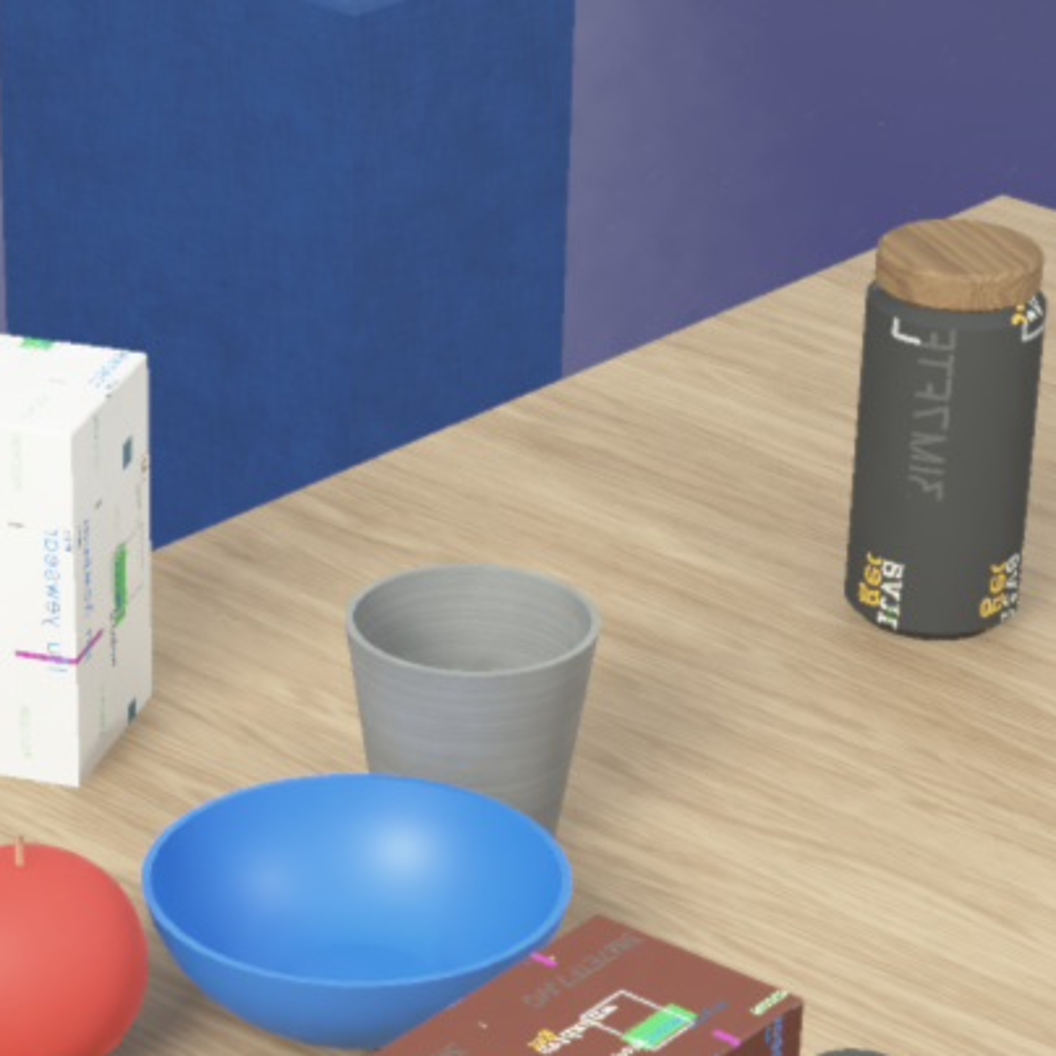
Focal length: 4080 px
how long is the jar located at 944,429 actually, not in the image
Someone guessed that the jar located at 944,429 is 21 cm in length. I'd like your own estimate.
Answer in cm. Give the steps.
Depth ≈ 154.0 cm
Endpoints: (930, 640), (962, 220)
Apparent size = √((962 − 930)² + (640 − 220)²) = 421 px
True size = depth × apparent size ÷ focal length = 154.0 × 421 ÷ 4080 = 15.9 cm
